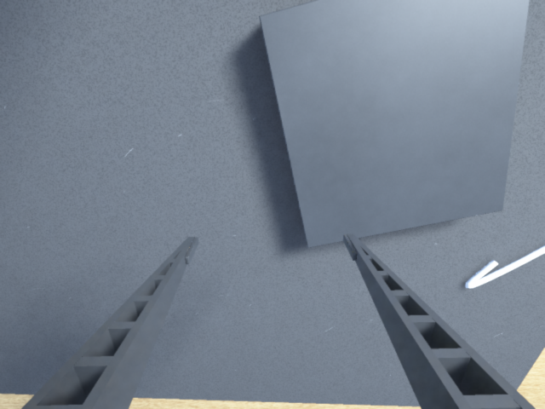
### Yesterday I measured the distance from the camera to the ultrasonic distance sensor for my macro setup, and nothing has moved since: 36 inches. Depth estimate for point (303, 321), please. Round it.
15 inches or so.

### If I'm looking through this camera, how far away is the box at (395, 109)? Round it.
It's roughly 9 inches from the lens.

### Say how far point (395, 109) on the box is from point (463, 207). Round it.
My estimate is 5 inches.

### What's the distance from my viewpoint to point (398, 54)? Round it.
The camera is 9 inches from point (398, 54).

